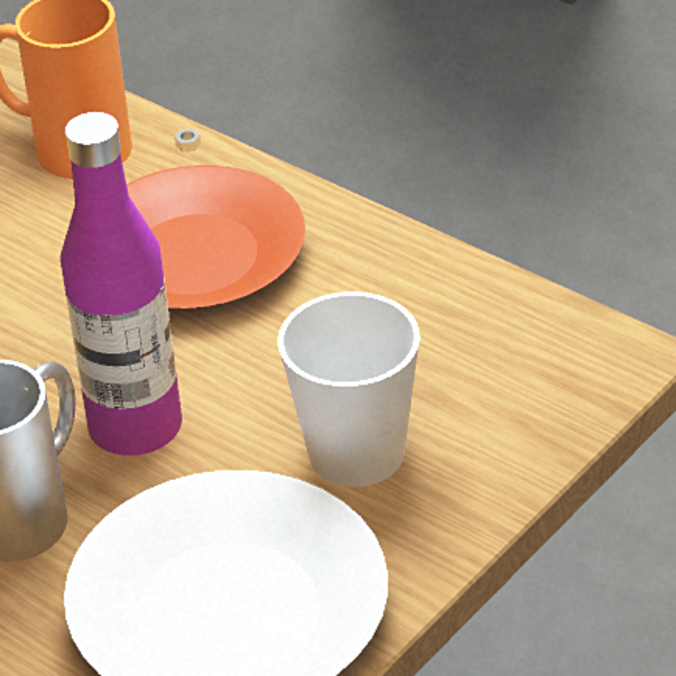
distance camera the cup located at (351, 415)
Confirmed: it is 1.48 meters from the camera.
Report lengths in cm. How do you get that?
Distance from the camera ≈ 148.0 cm, as given
So the depth is 148.0 cm.
